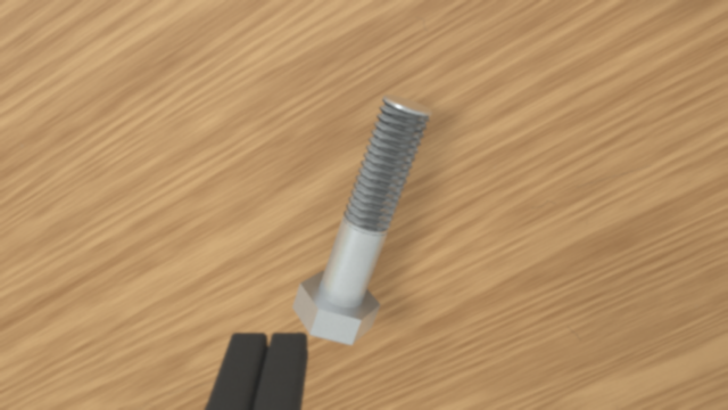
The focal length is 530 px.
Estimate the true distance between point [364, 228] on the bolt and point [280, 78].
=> It's about 6.7 cm.
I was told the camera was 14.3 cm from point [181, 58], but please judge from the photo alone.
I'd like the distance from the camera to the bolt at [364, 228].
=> Approximately 20.8 cm.
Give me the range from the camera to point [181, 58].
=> Estimated at 20.6 cm.
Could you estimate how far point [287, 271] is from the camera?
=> Roughly 24.2 cm from the viewpoint.
